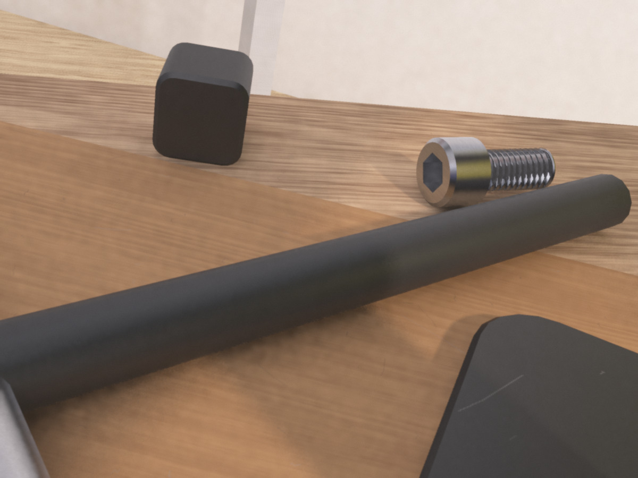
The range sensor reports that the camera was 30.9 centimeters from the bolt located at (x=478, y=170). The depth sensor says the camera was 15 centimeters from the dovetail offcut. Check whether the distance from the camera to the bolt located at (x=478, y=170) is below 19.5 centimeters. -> no
